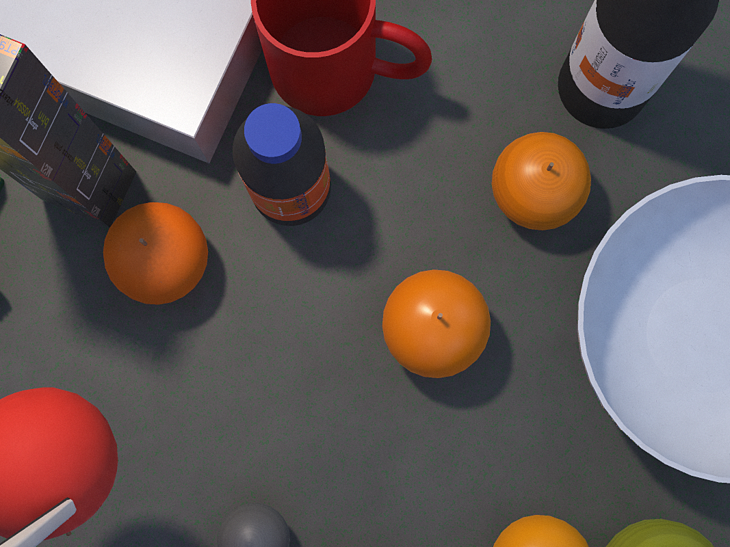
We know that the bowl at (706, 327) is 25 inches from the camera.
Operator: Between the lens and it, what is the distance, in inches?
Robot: 25 inches.
